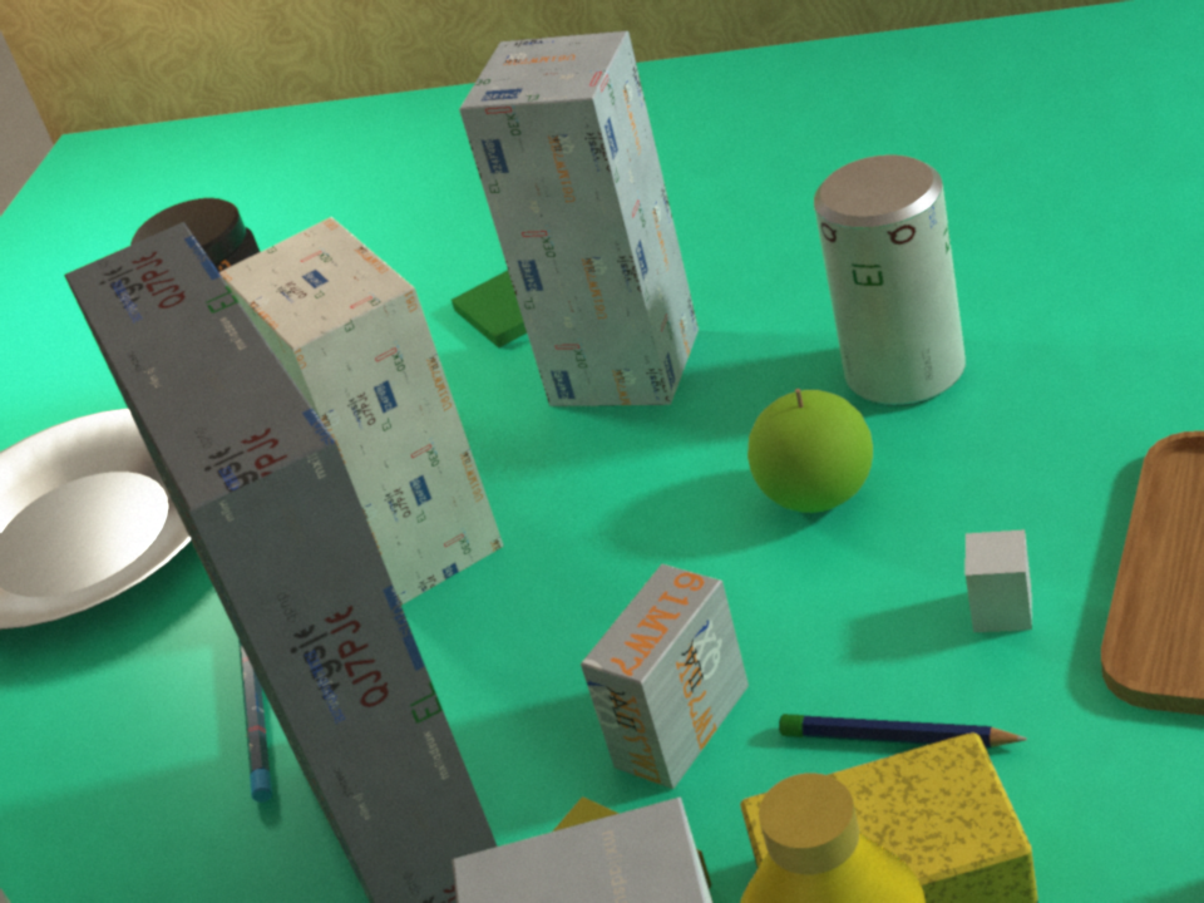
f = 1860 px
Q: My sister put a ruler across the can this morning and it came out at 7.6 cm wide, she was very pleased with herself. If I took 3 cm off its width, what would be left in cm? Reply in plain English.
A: It works out to 4.6 cm.
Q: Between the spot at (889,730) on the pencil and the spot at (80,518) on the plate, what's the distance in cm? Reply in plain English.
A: The distance from the spot at (889,730) on the pencil to the spot at (80,518) on the plate is 60.8 cm.
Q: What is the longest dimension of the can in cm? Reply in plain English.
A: Along its longest axis, the can measures 15.6 cm.
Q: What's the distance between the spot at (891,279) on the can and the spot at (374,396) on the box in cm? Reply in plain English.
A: A string stretched from the spot at (891,279) on the can to the spot at (374,396) on the box would measure 31.7 cm.
